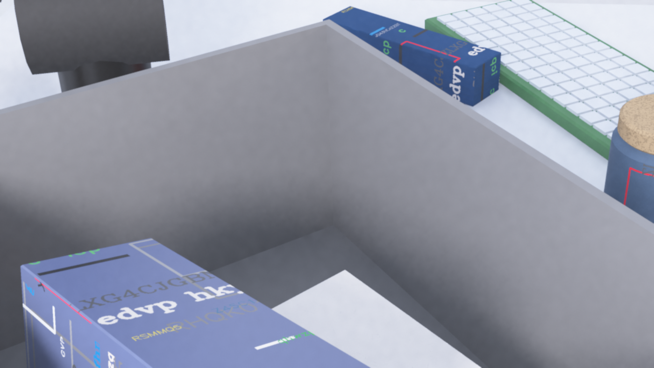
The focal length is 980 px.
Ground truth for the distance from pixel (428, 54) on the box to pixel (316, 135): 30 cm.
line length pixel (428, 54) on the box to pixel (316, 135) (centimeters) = 30
